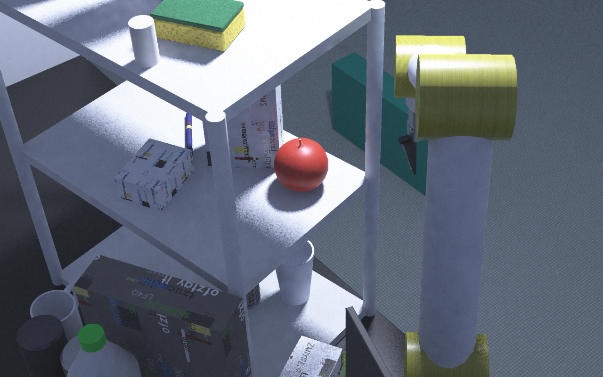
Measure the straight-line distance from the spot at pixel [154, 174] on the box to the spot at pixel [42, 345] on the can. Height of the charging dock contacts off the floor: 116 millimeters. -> 297 millimeters
